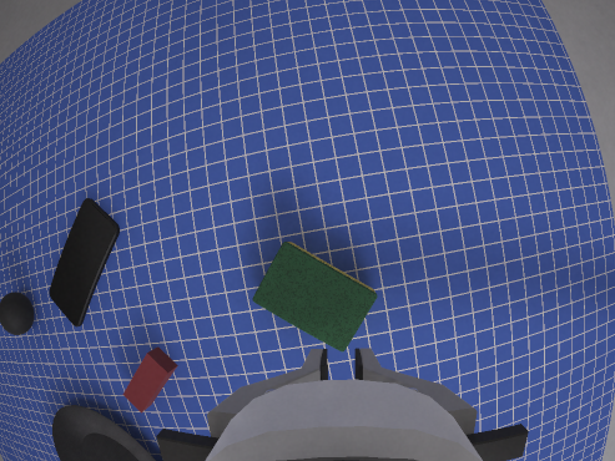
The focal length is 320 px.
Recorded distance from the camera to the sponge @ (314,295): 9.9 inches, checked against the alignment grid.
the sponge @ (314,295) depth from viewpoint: 9.9 inches
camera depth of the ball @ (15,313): 10.9 inches
